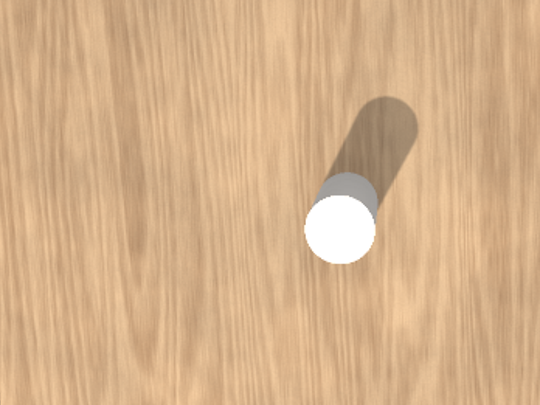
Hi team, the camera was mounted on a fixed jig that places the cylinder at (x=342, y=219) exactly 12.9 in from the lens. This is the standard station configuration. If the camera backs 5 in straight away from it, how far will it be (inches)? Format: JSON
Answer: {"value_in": 17.9}
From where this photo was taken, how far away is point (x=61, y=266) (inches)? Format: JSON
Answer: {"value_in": 15.9}
